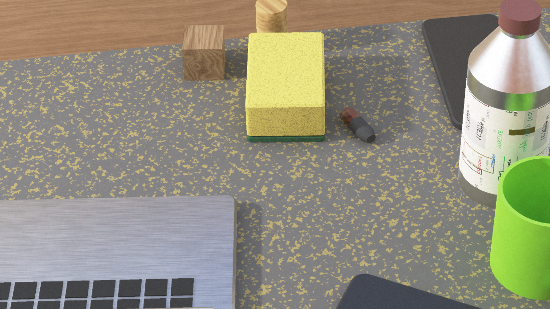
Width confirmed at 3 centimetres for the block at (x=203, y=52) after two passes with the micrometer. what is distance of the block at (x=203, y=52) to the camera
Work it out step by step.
Real size = 3.0 cm, as given
Opposite edges: (182, 53), (225, 52)
Size in pixels = √((225 - 182)² + (53 - 52)²) = 43 px
Focal length ≈ 1370 px
Depth = focal length × real size / size in pixels = 1370 × 3.0 / 43 = 95.6 cm
